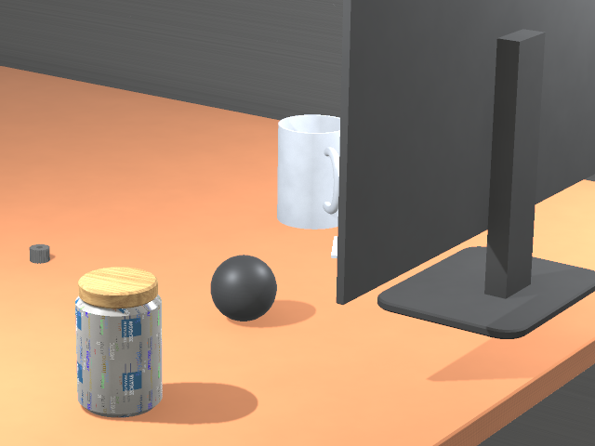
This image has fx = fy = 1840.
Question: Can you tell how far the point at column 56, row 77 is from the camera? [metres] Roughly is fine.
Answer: 2.8

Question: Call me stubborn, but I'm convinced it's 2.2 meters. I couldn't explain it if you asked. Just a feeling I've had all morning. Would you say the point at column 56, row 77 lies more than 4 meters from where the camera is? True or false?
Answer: false

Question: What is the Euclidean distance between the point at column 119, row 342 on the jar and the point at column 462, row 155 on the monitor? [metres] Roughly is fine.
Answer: 0.4

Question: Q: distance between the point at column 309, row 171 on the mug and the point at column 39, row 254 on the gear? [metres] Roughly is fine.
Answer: 0.3

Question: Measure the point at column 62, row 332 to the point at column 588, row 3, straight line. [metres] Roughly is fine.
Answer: 0.7

